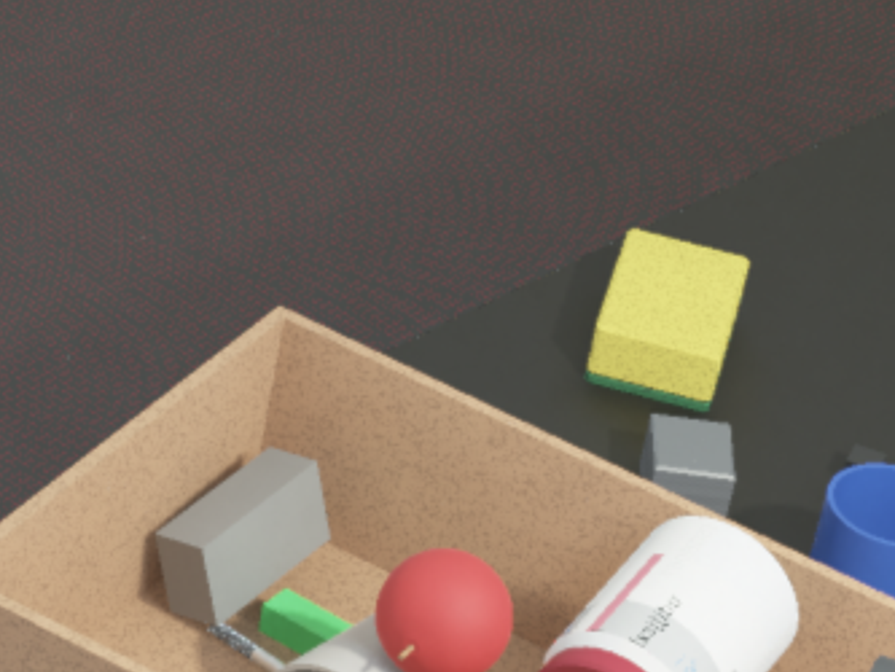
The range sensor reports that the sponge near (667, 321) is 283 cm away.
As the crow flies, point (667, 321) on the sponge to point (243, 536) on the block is 35 cm.
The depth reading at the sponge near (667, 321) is 283 cm.
